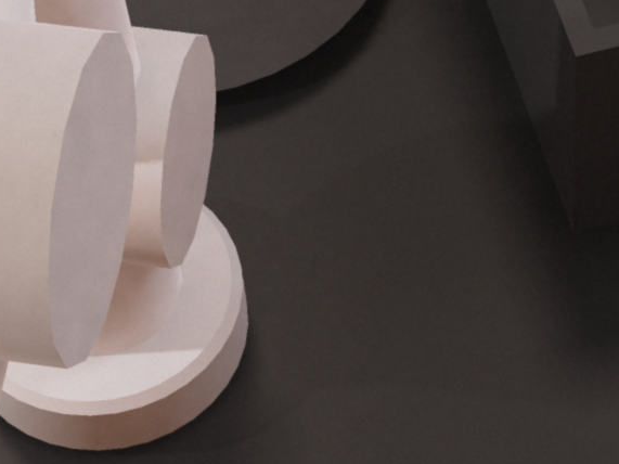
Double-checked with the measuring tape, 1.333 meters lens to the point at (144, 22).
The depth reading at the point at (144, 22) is 1.333 meters.
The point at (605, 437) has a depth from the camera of 1.209 meters.
